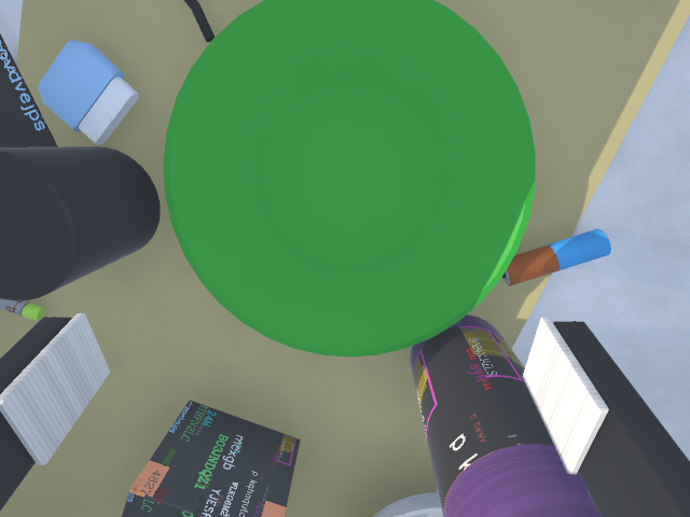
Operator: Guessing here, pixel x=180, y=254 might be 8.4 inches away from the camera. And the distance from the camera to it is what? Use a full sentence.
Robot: The camera depth at pixel x=180, y=254 is 8.6 inches.
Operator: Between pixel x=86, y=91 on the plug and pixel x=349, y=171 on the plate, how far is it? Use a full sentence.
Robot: The distance from pixel x=349, y=171 on the plate to pixel x=86, y=91 on the plug is 5.1 inches.
